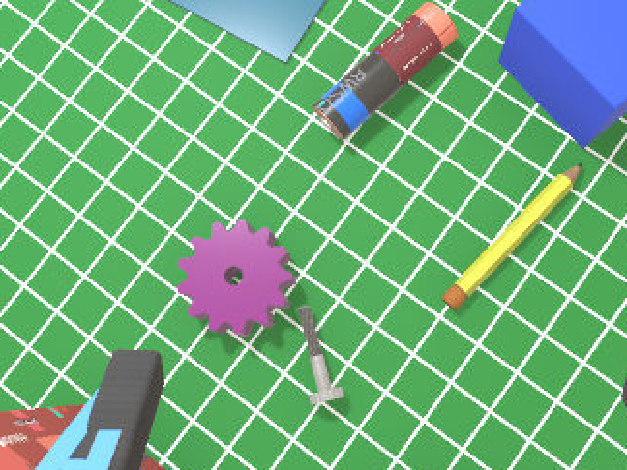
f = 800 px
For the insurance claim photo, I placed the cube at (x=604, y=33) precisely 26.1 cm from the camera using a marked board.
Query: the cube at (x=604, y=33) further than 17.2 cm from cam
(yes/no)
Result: yes
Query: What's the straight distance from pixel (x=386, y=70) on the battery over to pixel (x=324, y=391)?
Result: 12 cm
